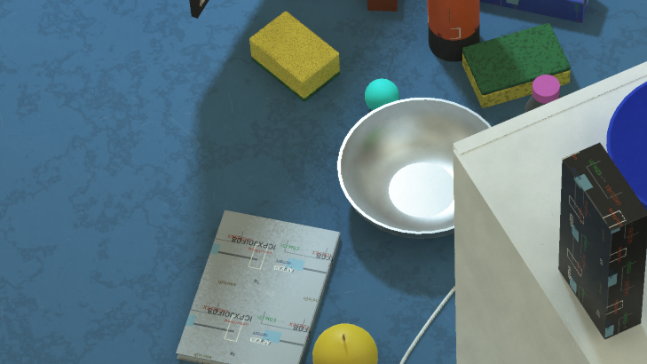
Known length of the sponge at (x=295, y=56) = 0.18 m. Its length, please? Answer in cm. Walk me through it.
Actual span ≈ 18.0 cm (from the question)
Answer: 18.0 cm
